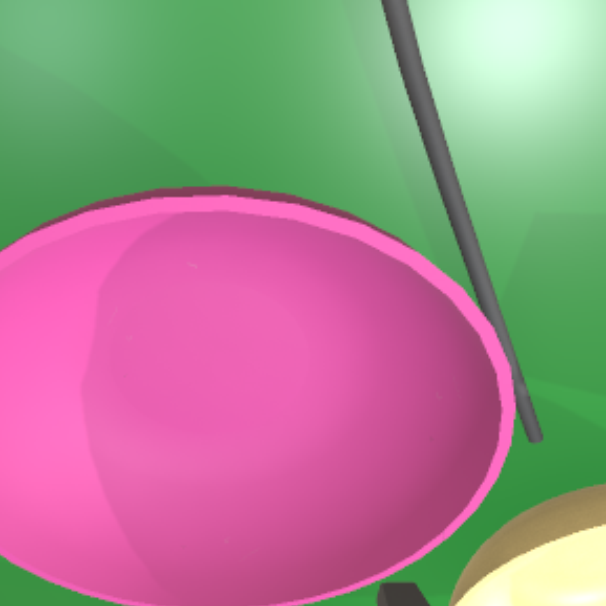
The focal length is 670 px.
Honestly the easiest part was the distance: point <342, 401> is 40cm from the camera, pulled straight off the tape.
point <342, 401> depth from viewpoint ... 40cm
